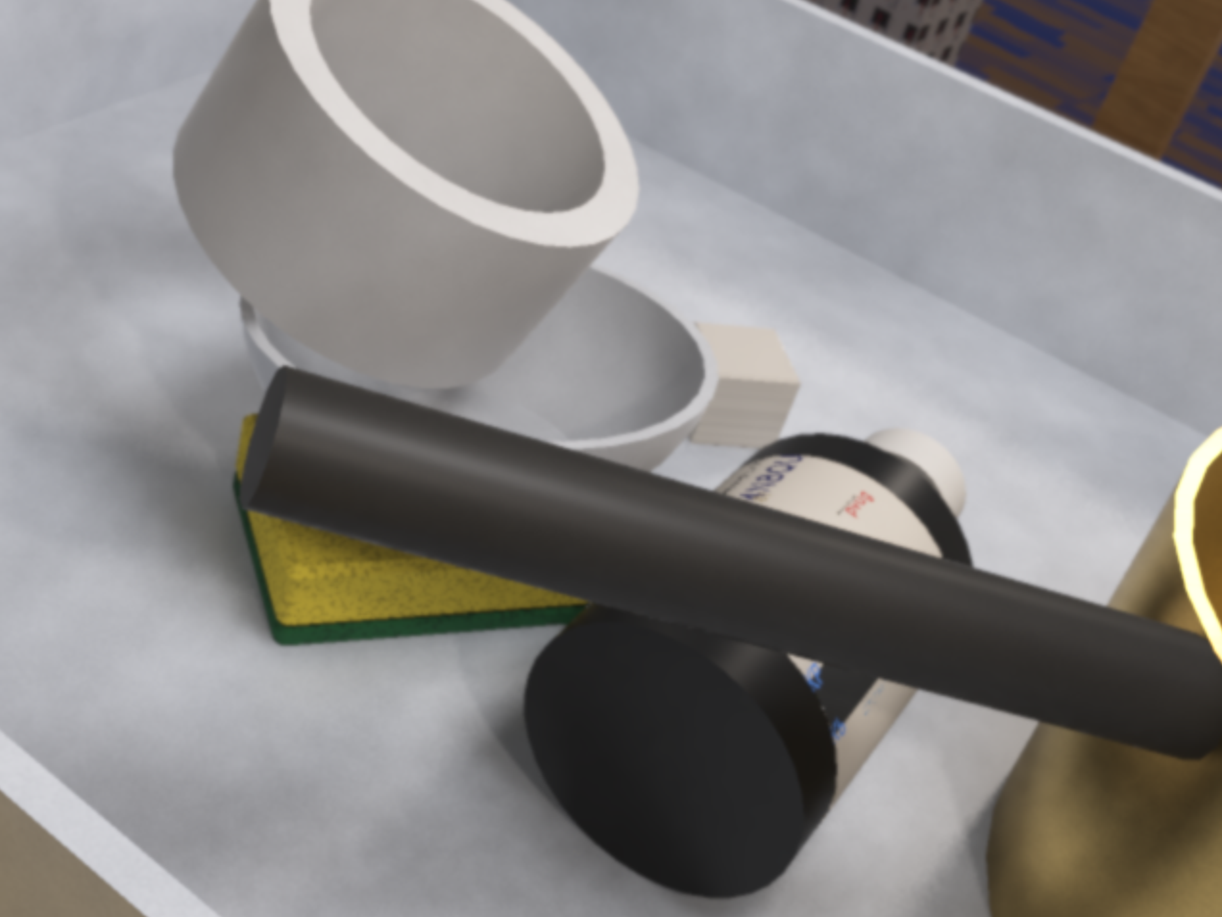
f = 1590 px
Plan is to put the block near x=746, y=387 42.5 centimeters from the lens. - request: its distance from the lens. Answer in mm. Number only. 437
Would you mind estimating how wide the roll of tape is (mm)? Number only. 88
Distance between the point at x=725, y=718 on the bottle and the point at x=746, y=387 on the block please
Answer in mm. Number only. 157
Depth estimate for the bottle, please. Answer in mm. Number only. 295
